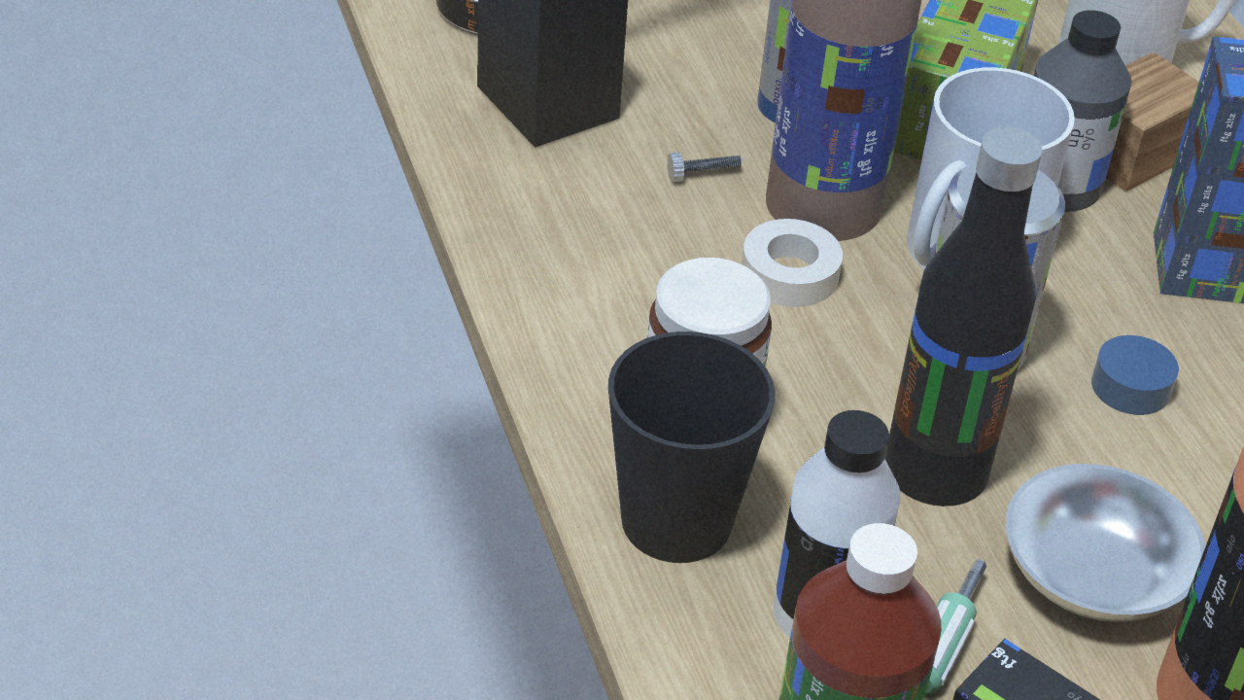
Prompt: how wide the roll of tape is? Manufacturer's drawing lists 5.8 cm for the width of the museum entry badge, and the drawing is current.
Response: 6 cm.

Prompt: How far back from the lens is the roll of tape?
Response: 131.7 cm.

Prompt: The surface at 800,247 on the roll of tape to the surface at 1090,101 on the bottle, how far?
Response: 20.2 cm.

